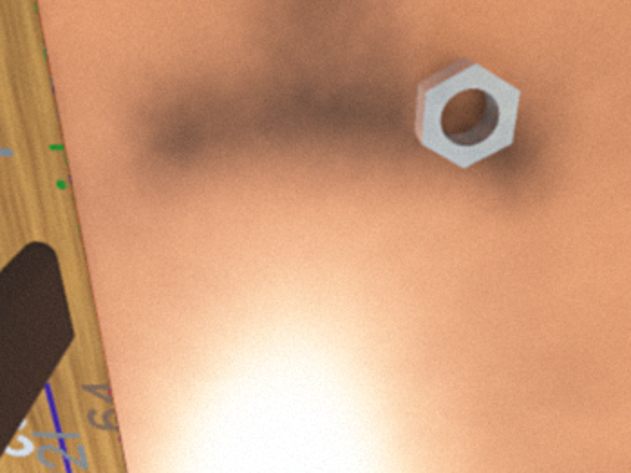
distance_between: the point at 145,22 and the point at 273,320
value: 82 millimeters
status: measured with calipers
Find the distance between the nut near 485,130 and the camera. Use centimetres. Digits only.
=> 11.9
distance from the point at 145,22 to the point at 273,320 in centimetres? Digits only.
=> 8.2
